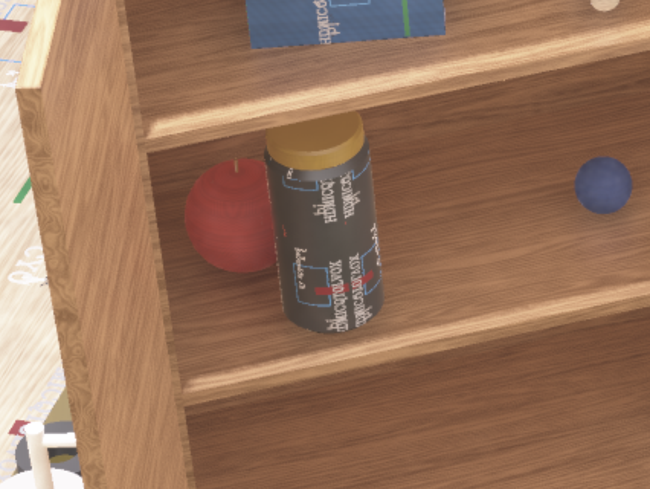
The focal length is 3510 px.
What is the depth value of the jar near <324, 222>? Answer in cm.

228

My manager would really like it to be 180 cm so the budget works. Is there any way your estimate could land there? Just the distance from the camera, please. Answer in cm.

228

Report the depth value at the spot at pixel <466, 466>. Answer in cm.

254

